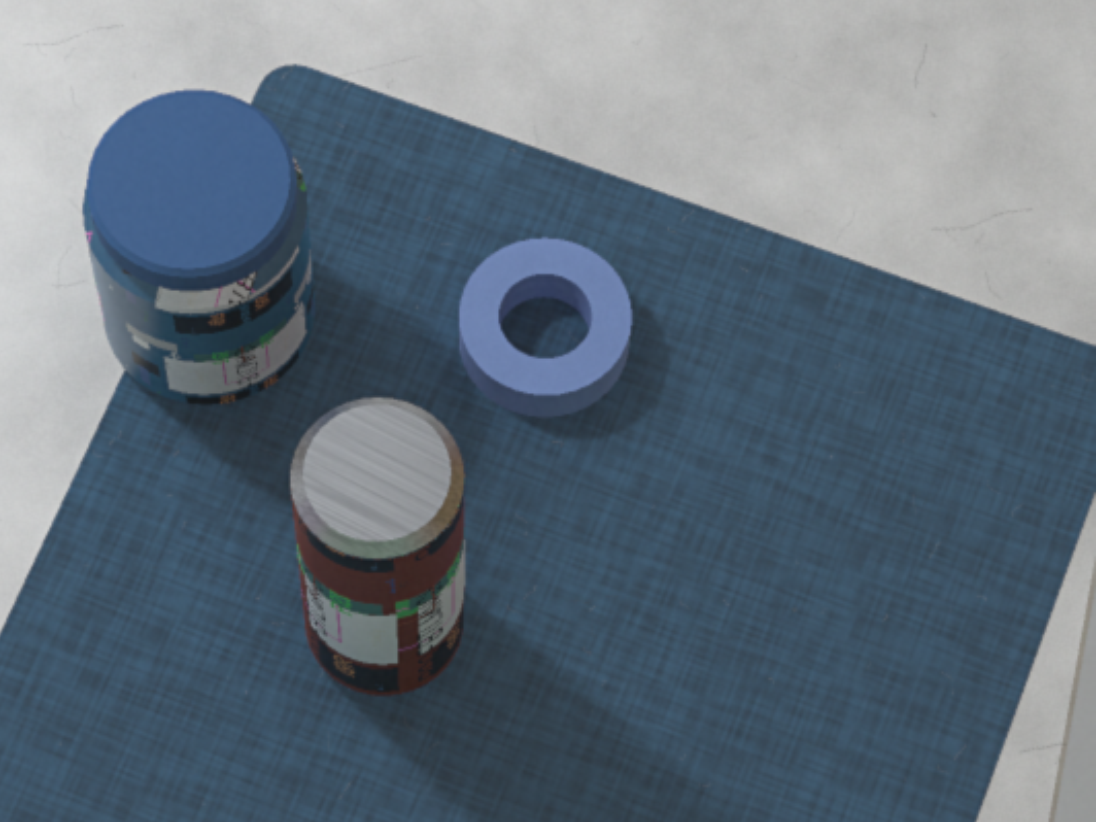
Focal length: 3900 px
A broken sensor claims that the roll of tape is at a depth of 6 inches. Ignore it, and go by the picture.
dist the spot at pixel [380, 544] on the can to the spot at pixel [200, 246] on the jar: 5.2 inches
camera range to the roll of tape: 52.8 inches
